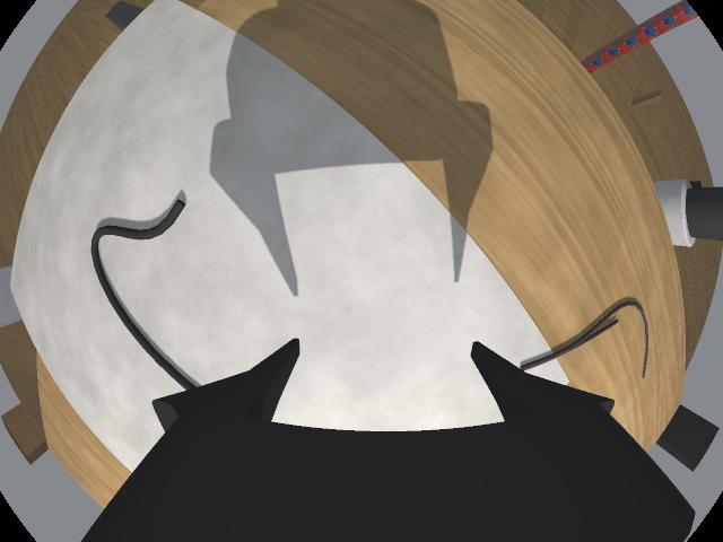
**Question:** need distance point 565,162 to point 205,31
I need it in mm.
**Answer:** 287 mm

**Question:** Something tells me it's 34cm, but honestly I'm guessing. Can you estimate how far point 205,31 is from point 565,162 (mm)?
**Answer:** 287 mm

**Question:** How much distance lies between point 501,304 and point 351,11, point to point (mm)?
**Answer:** 225 mm

